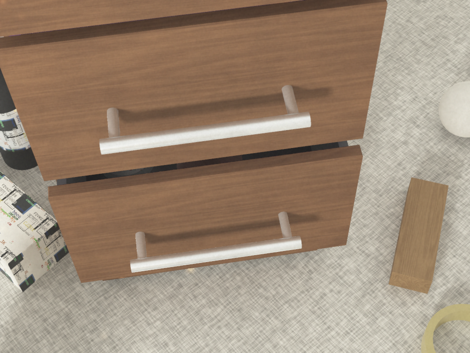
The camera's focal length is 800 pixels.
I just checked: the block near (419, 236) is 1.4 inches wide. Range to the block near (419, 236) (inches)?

28.7

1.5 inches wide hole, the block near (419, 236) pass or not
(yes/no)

Yes.

